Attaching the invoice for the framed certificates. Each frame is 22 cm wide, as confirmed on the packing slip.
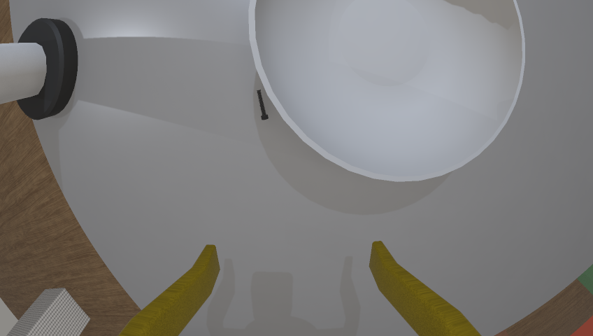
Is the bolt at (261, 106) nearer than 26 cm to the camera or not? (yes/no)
yes
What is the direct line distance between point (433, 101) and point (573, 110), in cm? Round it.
20
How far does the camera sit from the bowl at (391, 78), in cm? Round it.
16
